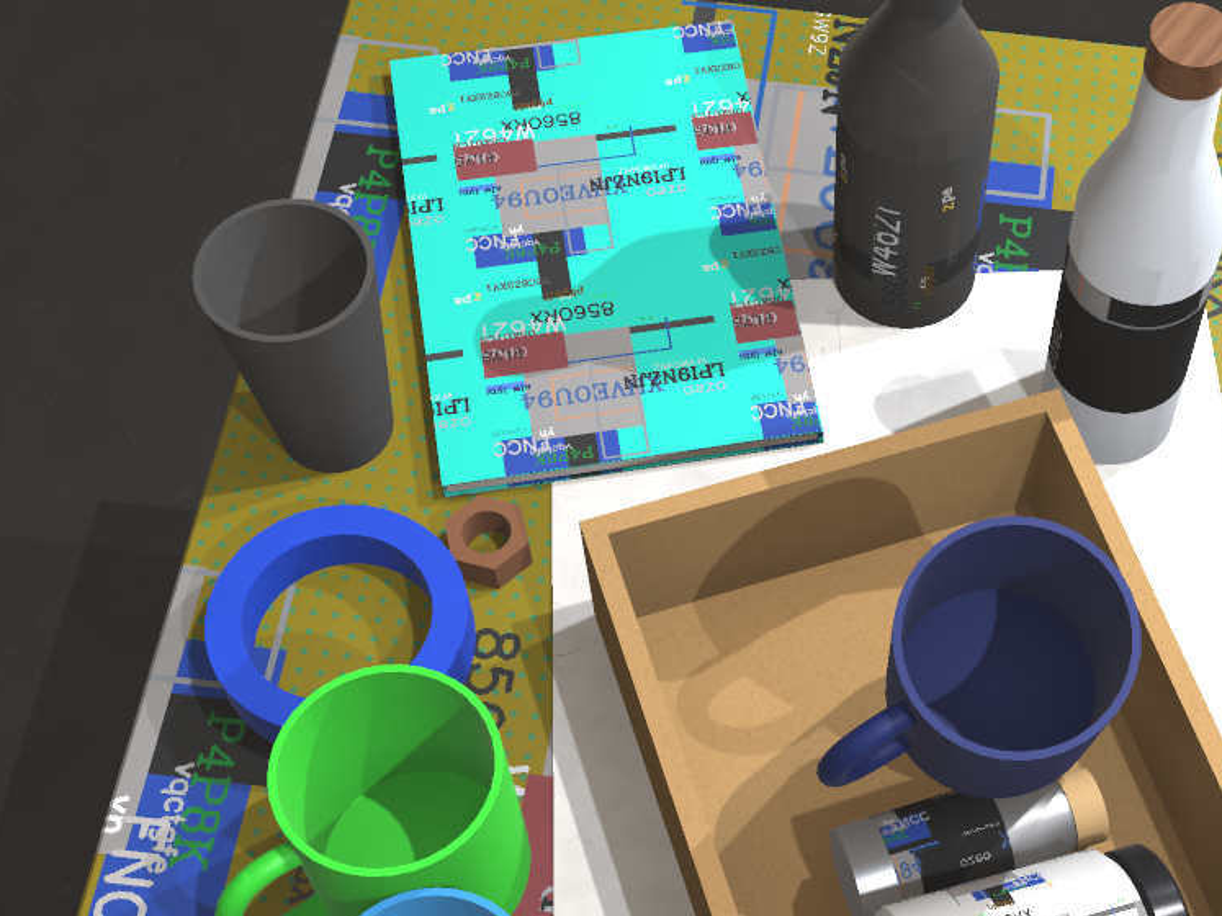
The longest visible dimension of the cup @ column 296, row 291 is 11 cm.
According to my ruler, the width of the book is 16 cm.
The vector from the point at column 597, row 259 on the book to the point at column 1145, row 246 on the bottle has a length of 27 cm.
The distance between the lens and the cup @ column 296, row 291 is 87 cm.
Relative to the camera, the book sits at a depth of 95 cm.
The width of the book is 16 cm.
